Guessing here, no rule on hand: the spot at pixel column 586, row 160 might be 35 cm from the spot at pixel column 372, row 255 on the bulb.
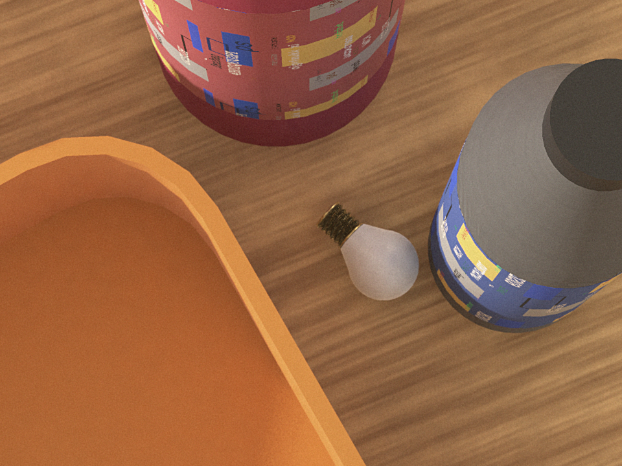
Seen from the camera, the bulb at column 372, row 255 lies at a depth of 55 cm.
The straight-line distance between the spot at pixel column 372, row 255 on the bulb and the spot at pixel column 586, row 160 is 17 cm.
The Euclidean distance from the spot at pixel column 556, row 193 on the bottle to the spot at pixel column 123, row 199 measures 21 cm.
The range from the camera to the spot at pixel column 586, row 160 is 38 cm.
